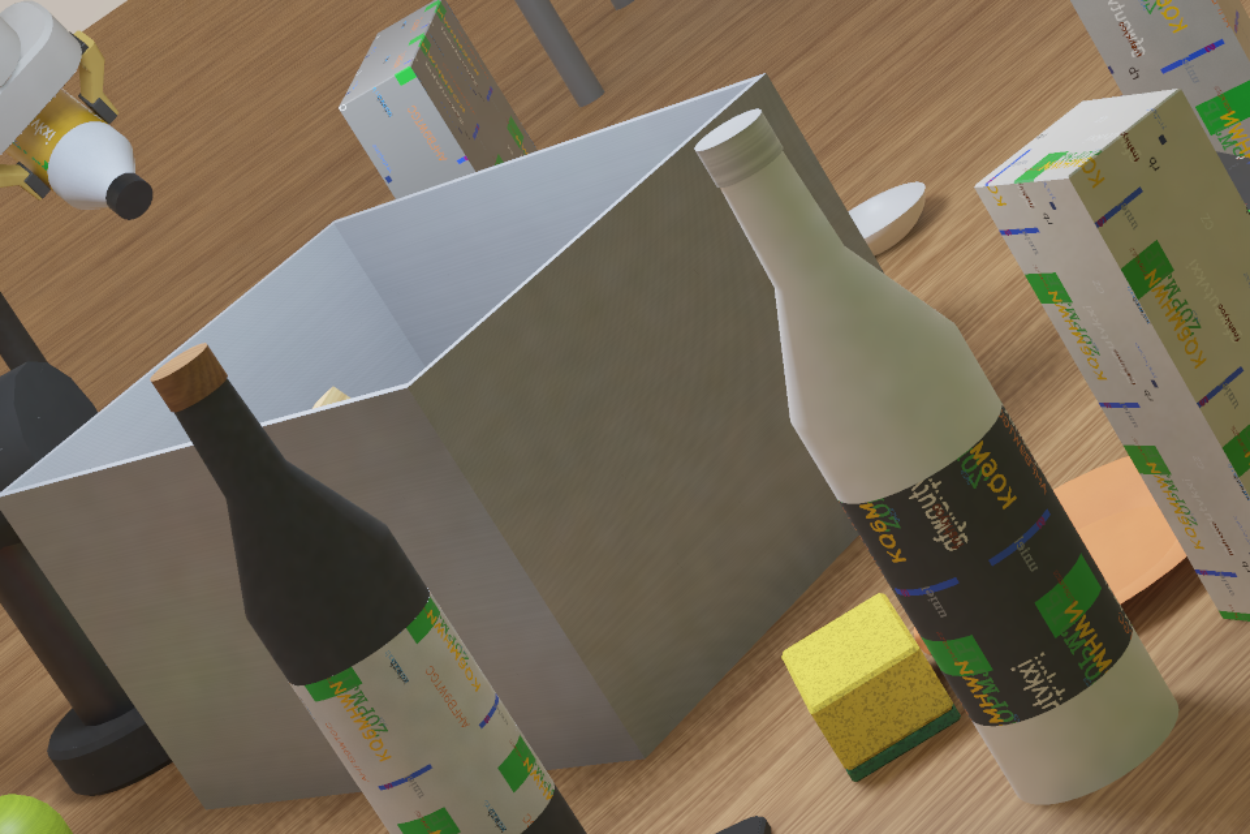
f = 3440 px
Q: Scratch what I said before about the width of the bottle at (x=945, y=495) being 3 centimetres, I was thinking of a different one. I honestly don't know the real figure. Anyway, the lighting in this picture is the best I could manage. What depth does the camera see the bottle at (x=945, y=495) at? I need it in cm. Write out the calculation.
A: Actual span ~ 7.4 cm
Edges: (839, 500), (1001, 403)
Span in pixels = sqrt((1001 - 839)**2 + (500 - 403)**2) = 189 px
Depth = focal length * actual span / span in pixels = 3440 * 7.4 / 189 = 134.7 cm
